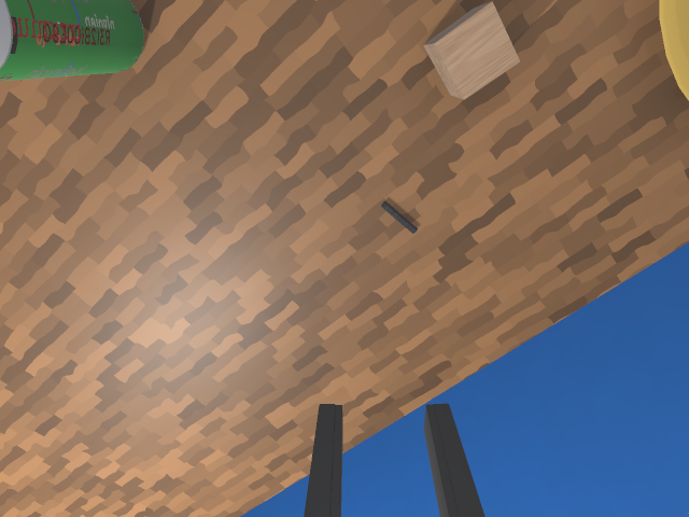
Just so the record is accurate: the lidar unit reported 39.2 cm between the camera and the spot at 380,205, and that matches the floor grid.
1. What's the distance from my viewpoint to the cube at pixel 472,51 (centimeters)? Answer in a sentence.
The scene depth at the cube at pixel 472,51 is 29.7 cm.
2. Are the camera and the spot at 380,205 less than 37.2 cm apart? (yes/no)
No
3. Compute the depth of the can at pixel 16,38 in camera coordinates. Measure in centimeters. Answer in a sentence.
The distance from the camera to the can at pixel 16,38 is 20.2 cm.
